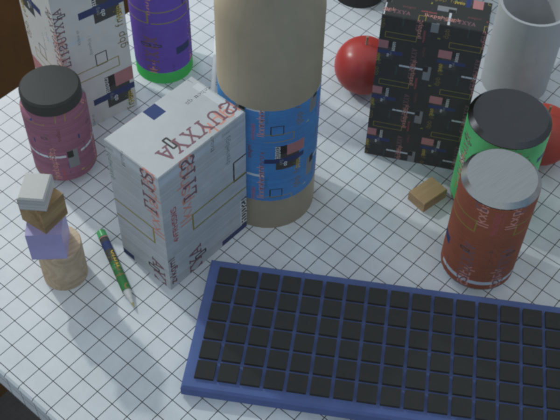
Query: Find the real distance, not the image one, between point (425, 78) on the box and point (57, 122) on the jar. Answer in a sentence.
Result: The segment joining point (425, 78) on the box and point (57, 122) on the jar has a length of 0.333 metres.
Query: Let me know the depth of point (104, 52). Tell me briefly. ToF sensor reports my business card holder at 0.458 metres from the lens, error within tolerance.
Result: The distance from the camera to point (104, 52) is 0.932 metres.
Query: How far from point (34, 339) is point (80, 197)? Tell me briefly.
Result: As the crow flies, point (80, 197) to point (34, 339) is 0.158 metres.
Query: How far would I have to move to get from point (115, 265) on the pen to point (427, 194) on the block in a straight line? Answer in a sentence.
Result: The vector from point (115, 265) on the pen to point (427, 194) on the block has a length of 0.298 metres.
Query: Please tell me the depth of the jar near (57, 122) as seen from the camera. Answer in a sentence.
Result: The jar near (57, 122) has a depth from the camera of 0.876 metres.
